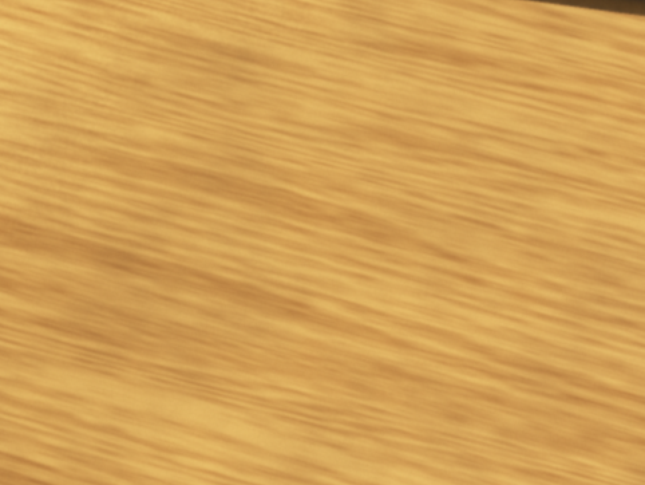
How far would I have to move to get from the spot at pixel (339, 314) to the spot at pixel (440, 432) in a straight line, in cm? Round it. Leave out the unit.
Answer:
8
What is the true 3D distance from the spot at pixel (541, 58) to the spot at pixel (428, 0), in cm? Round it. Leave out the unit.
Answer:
6
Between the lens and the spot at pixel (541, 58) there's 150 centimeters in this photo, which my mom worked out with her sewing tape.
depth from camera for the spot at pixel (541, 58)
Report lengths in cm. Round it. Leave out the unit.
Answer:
150
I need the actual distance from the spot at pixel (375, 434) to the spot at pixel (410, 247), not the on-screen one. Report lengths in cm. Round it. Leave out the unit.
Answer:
11
